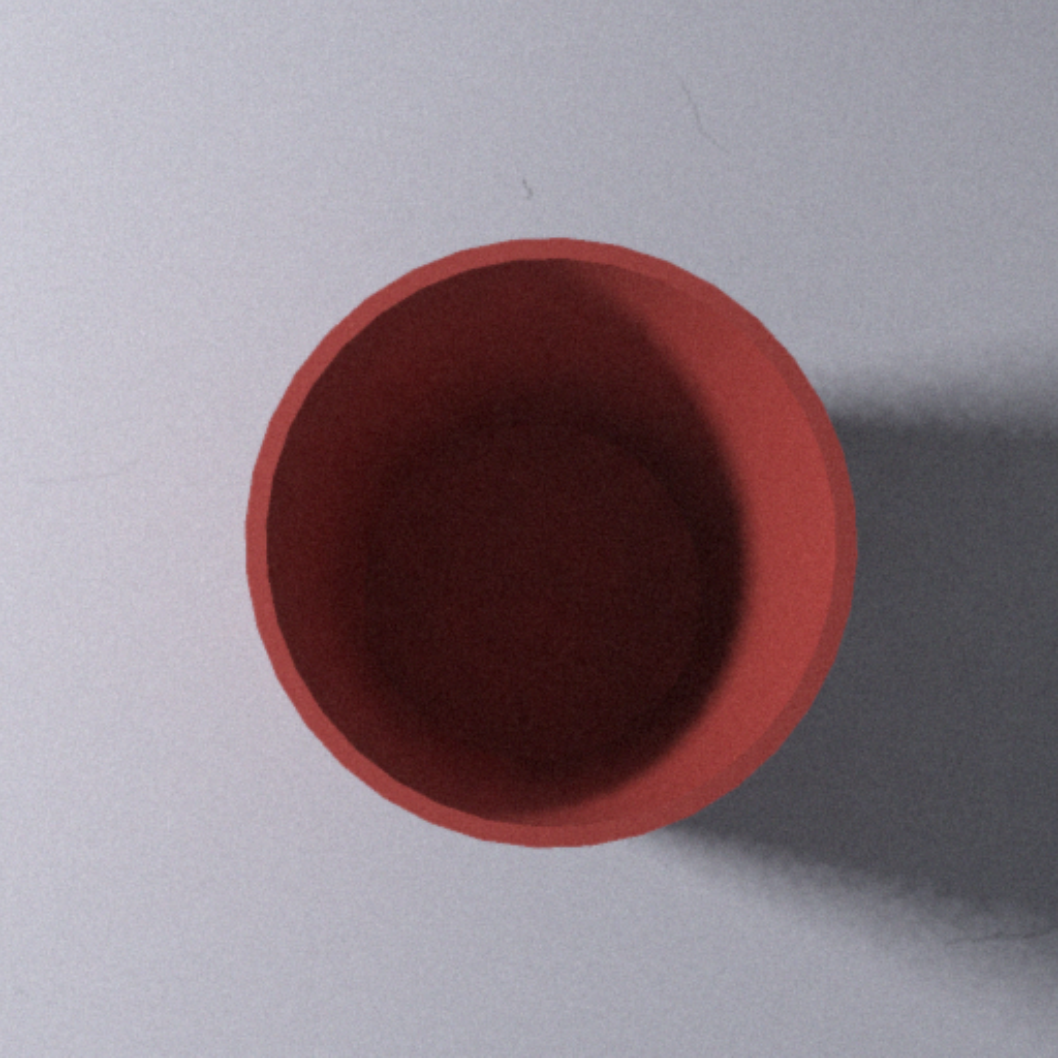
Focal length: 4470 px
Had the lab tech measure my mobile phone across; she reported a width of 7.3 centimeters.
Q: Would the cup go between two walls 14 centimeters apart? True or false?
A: True
